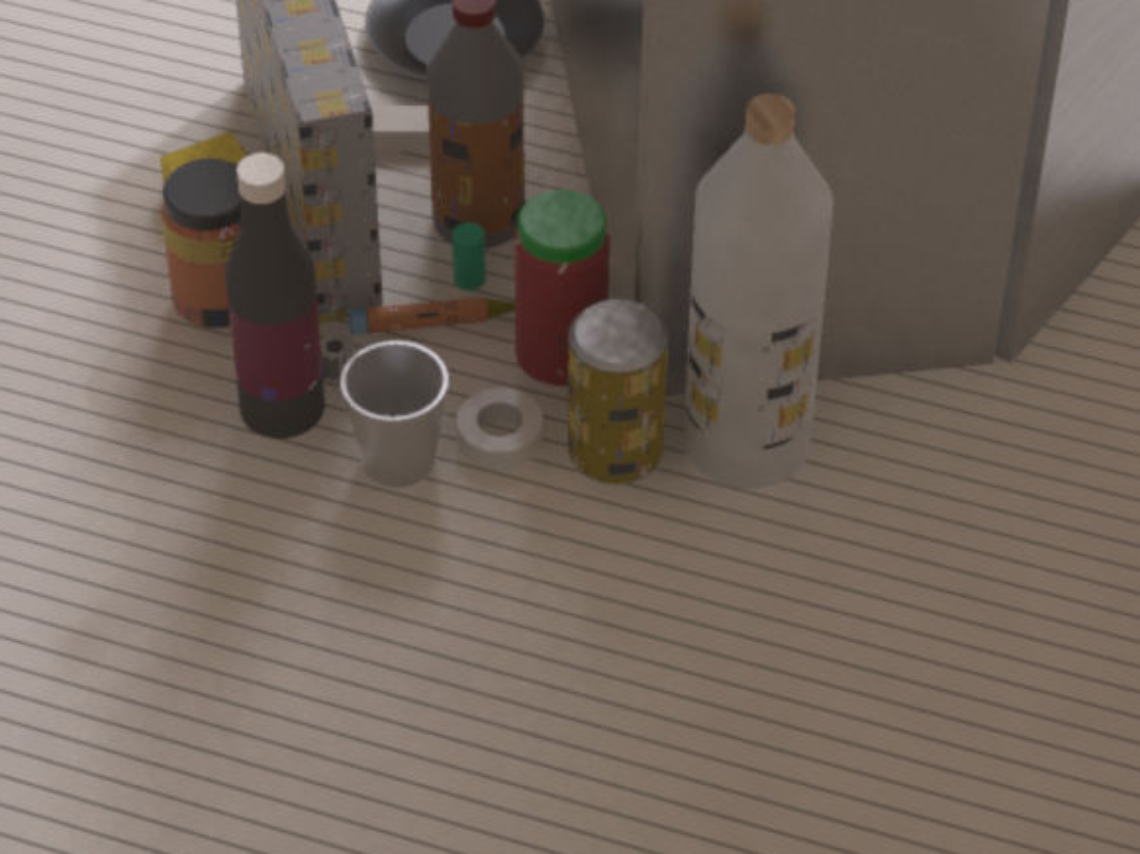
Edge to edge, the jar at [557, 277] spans 0.06m.
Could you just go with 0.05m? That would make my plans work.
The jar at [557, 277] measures 0.06m across.
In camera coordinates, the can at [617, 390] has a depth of 2.03m.
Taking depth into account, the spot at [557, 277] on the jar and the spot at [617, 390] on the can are 0.1m apart.
